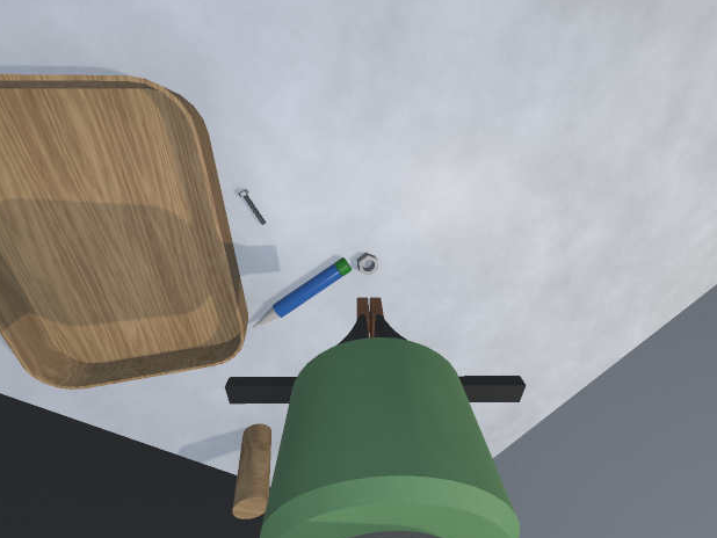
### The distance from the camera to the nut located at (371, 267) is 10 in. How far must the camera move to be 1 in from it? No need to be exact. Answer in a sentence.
That would be 9 in.

